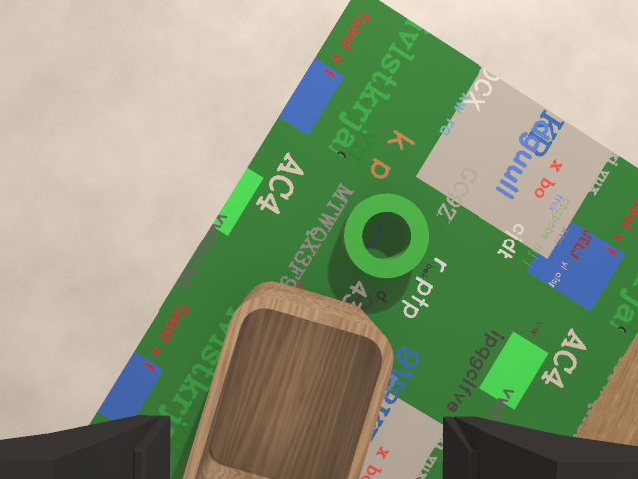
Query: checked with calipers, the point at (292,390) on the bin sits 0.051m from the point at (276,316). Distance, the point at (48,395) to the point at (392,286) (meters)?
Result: 0.241
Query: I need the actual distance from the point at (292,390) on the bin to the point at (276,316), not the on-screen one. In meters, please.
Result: 0.051
